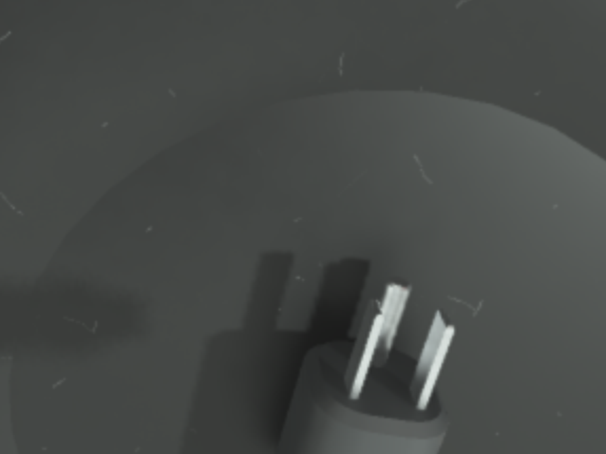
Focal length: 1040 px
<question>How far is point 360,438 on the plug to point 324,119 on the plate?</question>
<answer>2.3in</answer>
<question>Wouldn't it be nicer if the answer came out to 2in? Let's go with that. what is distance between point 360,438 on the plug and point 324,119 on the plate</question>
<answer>2.3in</answer>
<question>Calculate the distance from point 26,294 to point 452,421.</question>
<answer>3.7in</answer>
